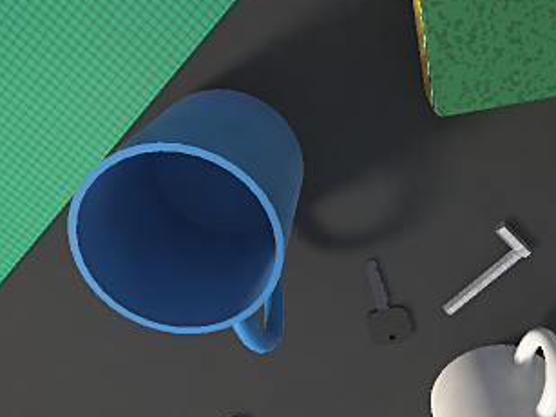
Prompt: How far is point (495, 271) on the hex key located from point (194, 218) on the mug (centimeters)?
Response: approx. 17 cm

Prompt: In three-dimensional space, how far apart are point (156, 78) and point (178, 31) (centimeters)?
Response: approx. 8.3 cm

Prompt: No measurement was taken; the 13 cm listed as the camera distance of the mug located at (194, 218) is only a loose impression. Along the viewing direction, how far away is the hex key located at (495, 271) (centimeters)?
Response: approx. 31.4 cm

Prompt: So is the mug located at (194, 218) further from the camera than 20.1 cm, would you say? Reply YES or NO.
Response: YES

